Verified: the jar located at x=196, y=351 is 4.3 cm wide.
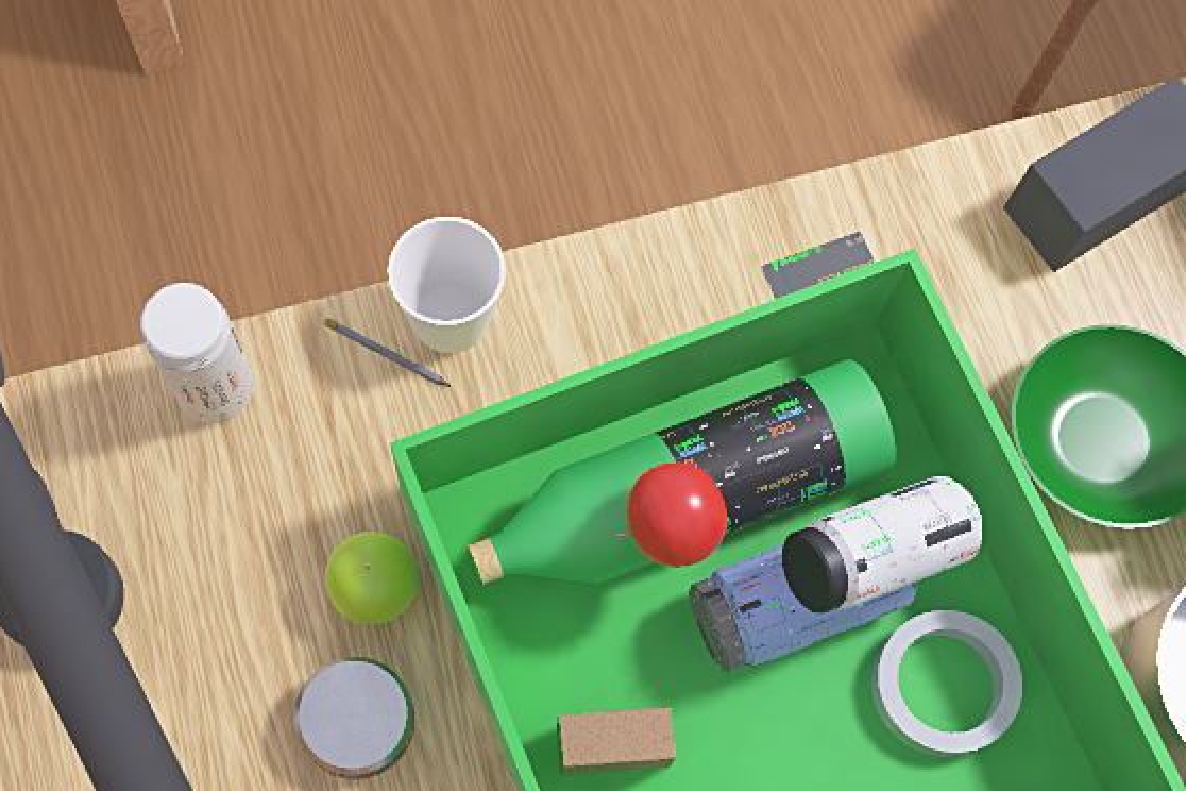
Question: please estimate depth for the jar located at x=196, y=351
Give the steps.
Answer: Actual size ≈ 4.3 cm (from the question)
Endpoints: (160, 371), (235, 334)
Apparent size = √((235 − 160)² + (371 − 334)²) = 84 px
Focal length ≈ 1680 px
Depth = focal length × actual size / apparent size = 1680 × 4.3 / 84 = 86.0 cm
